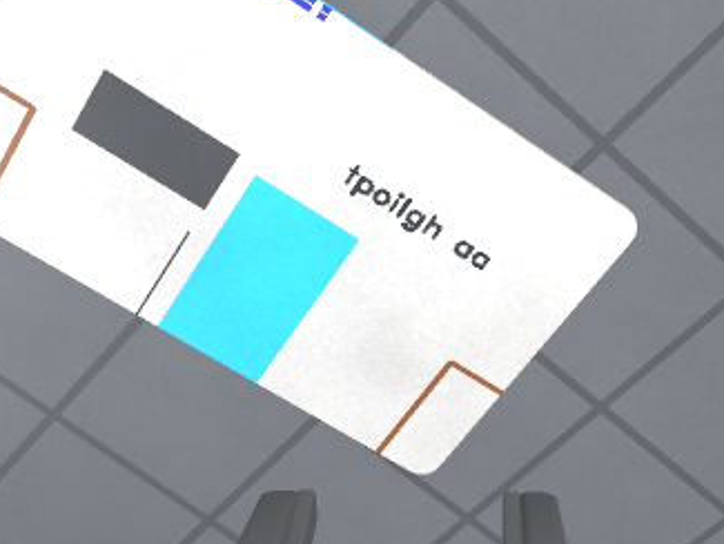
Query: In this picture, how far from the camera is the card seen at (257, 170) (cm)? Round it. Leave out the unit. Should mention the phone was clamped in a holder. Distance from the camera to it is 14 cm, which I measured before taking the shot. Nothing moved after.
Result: 14
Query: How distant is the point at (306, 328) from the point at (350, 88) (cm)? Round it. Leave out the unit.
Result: 4
